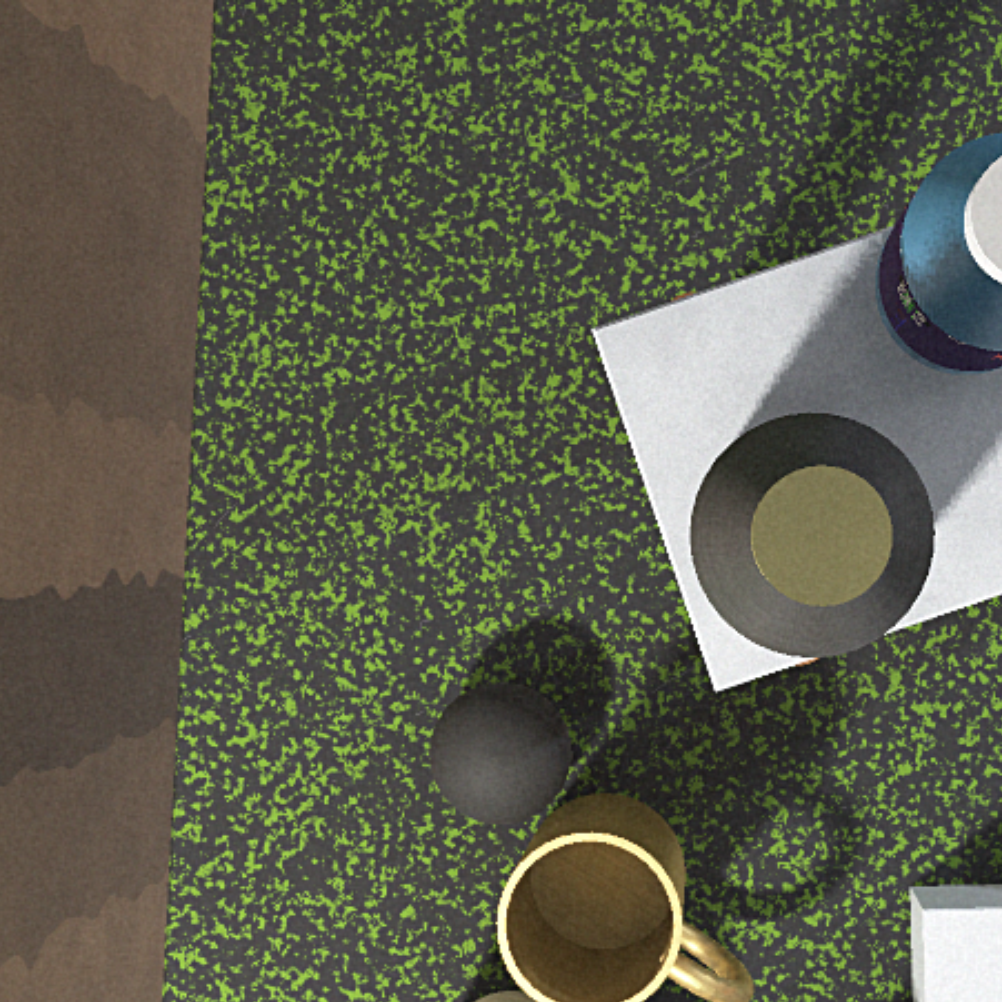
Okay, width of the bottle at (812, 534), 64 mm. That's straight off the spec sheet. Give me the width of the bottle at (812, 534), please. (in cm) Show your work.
True size = 6.4 cm, as given
Answer: 6.4 cm
